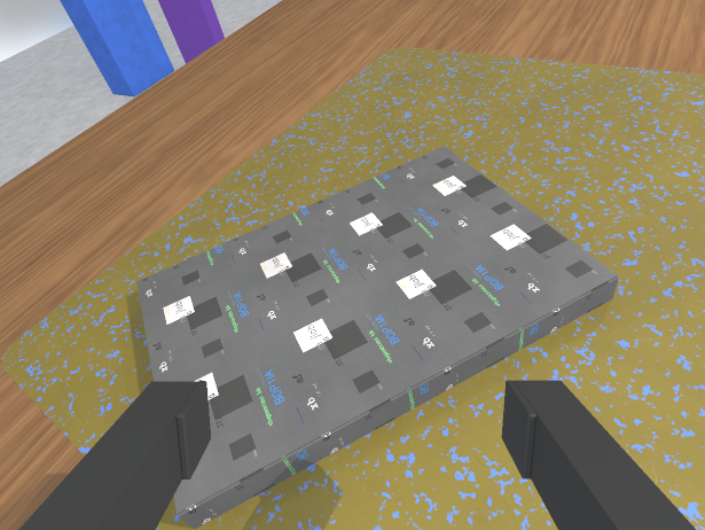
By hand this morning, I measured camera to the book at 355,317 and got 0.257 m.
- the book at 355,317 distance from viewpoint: 0.257 m
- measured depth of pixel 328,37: 0.61 m
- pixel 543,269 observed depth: 0.256 m
